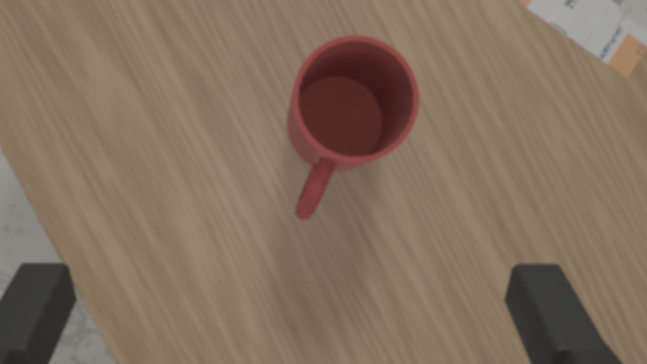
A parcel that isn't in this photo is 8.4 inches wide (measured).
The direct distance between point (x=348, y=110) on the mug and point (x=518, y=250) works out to 6 inches.
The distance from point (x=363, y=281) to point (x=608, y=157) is 7.5 inches.
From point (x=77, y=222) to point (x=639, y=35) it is 16 inches.
